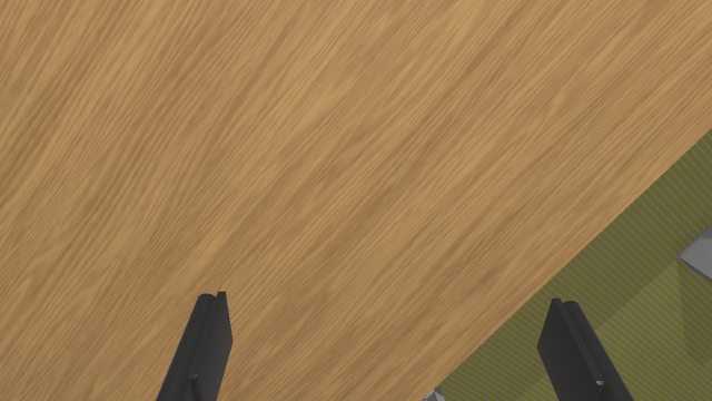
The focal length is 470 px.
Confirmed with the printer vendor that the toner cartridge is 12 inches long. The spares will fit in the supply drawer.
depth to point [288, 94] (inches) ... 12.3
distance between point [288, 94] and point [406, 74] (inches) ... 3.1
